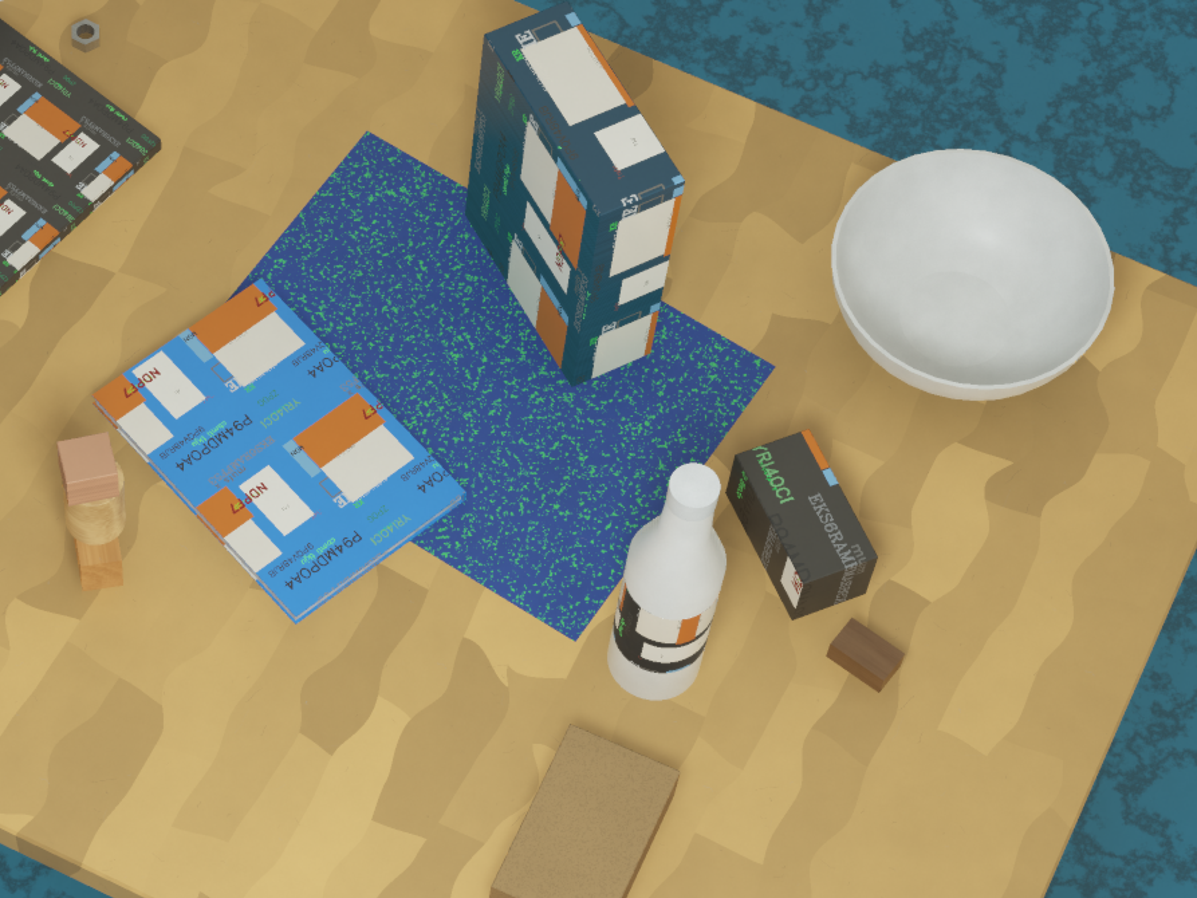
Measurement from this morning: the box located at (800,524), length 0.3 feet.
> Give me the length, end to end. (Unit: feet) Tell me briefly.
0.3 feet.
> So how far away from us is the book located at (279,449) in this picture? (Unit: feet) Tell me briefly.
The camera is 6.3 feet from the book located at (279,449).
